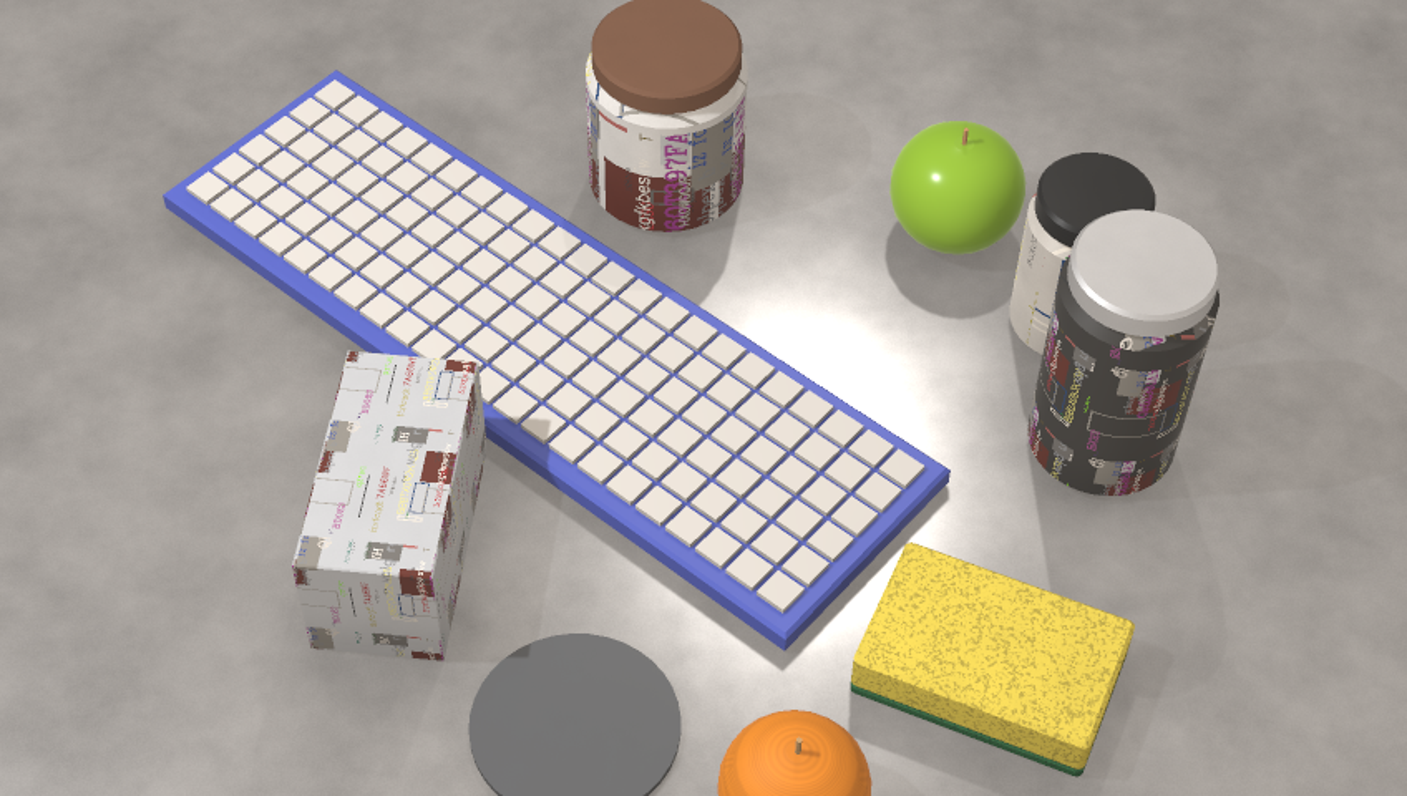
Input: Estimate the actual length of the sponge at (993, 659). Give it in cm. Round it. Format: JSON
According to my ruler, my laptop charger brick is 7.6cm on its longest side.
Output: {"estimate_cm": 11}
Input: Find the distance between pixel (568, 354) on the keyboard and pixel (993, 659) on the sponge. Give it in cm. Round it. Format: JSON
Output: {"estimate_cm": 27}
